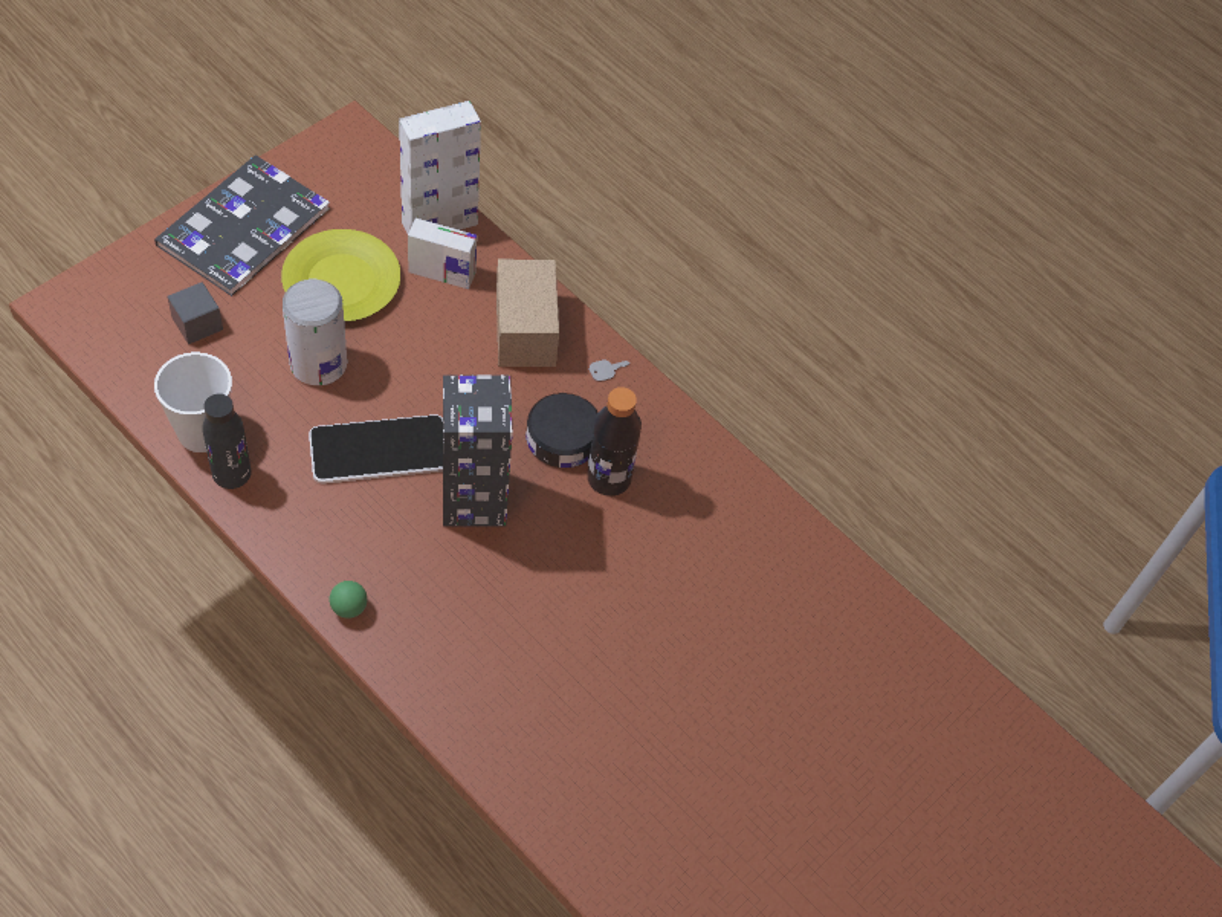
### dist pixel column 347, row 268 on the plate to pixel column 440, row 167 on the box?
17 cm

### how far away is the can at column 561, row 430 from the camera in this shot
188 cm

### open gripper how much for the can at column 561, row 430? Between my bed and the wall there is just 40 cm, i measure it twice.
7 cm

